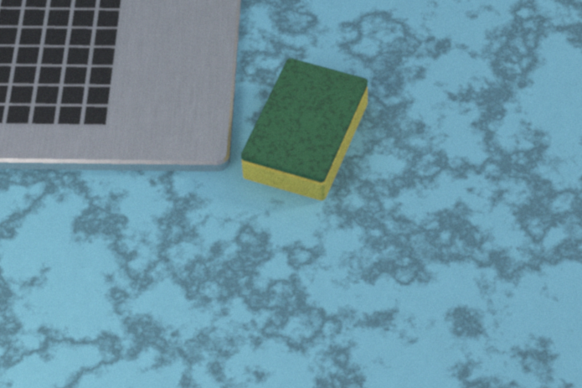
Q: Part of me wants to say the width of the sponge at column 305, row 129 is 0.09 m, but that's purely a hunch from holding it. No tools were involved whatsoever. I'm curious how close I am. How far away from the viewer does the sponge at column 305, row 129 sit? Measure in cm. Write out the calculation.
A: Physical size ≈ 6.7 cm
Endpoints: (263, 109), (347, 147)
Apparent size = √((347 - 263)² + (147 - 109)²) = 92 px
Focal length ≈ 1740 px
Distance from the camera = focal length × physical size / apparent size = 1740 × 6.7 / 92 = 126.7 cm
